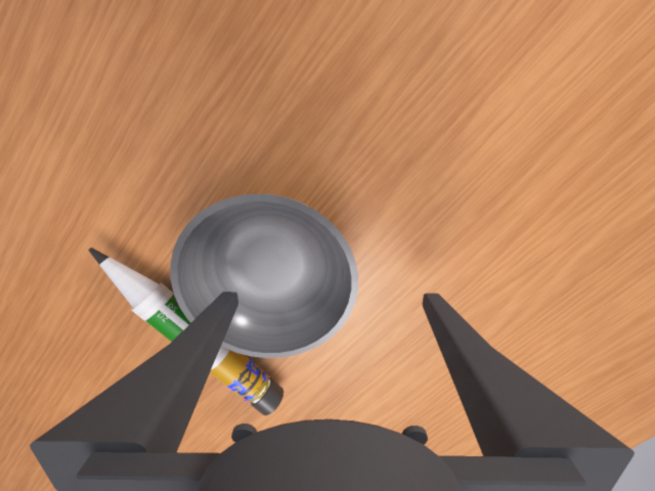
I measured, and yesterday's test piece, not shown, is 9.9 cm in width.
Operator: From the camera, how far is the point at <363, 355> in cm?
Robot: I'd estimate 18.3 cm.
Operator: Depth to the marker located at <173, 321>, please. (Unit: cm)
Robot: It's 15.1 cm away.
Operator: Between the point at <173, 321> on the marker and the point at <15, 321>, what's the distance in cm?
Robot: roughly 9.7 cm
